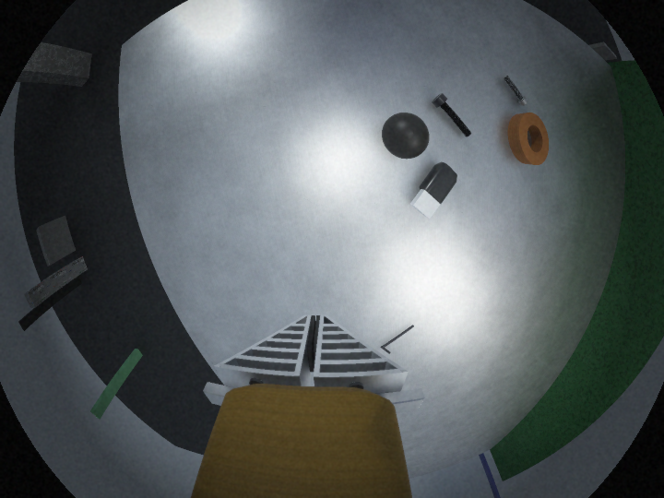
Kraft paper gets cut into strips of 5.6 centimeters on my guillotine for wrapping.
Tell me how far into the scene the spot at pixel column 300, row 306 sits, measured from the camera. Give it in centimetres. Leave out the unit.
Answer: 23.9
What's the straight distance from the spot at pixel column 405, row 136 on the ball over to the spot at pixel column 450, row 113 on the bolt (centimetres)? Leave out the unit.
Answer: 7.1
